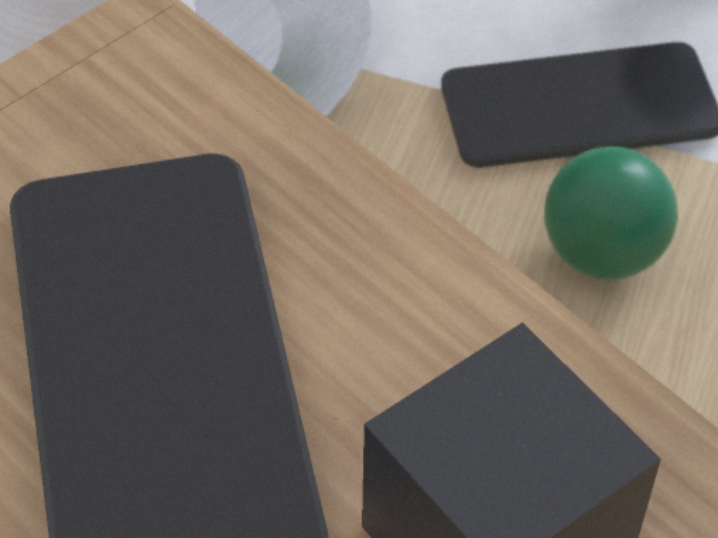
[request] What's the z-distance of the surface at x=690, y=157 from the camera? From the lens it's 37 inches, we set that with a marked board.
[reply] 37 inches.
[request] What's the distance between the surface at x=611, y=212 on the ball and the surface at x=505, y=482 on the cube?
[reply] About 17.8 inches.
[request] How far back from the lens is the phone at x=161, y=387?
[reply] About 18.4 inches.
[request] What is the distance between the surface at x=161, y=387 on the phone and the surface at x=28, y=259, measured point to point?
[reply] About 2.4 inches.
